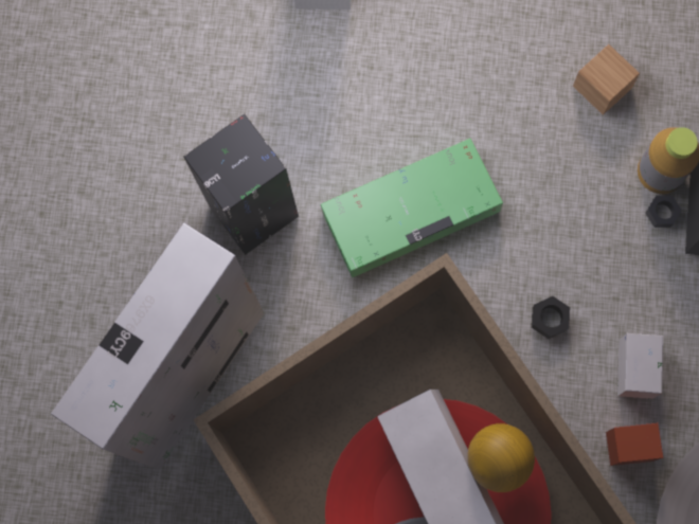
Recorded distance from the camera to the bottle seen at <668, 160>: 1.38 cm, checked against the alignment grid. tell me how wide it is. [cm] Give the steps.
1.38 cm can't be right, so I'll go by the picture.
Distance ≈ 137.8 cm
Opposite edges: (649, 145), (688, 174)
Size in pixels = √((688 − 649)² + (174 − 145)²) = 49 px
Focal length ≈ 1310 px
True size = distance × size in pixels ÷ focal length = 137.8 × 49 ÷ 1310 = 5.2 cm
